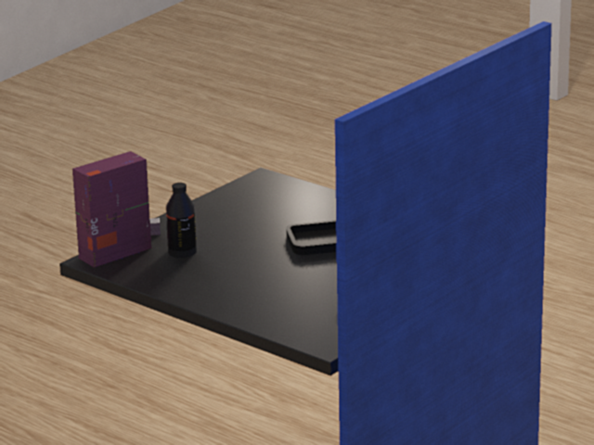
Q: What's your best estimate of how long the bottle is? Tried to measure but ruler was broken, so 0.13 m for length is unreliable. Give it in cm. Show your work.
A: Depth ≈ 421.0 cm
Edges: (179, 182), (182, 256)
Size in the image = √((182 - 179)² + (256 - 182)²) = 74 px
Focal length ≈ 2040 px
Actual size = depth × size in the image / focal length = 421.0 × 74 / 2040 = 15.3 cm
